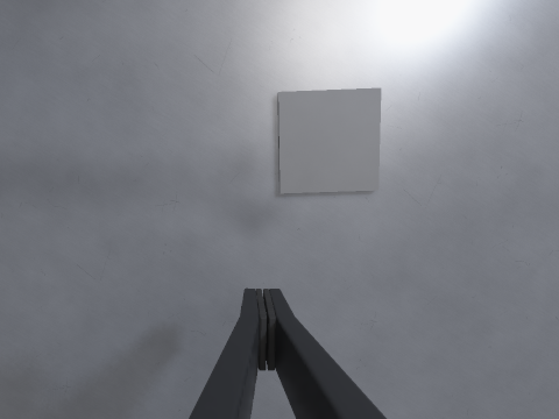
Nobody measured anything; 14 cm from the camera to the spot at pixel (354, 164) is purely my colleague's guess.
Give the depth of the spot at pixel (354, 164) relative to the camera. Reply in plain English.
21.8 cm from the camera.
